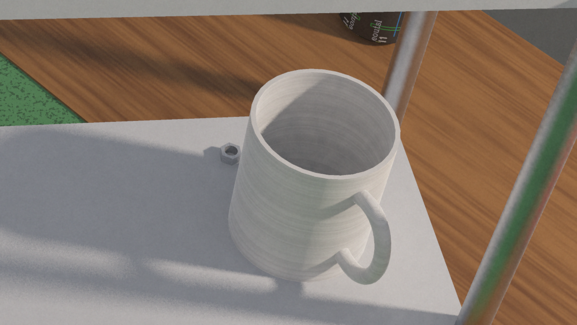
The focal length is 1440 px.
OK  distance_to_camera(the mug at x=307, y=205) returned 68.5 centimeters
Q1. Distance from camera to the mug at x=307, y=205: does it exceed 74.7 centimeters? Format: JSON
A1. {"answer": false}

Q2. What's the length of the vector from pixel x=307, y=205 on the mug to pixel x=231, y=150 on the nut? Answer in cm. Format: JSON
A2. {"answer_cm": 10.5}

